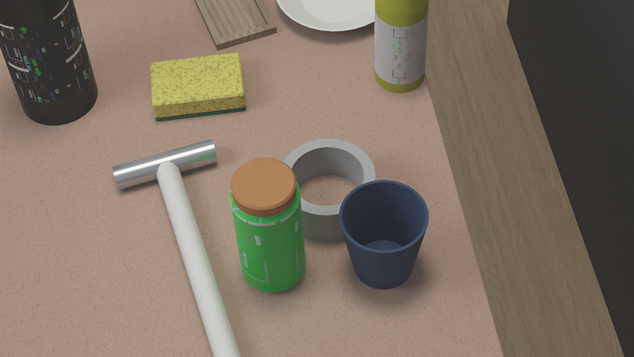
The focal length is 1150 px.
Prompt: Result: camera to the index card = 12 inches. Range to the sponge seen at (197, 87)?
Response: around 50.5 inches

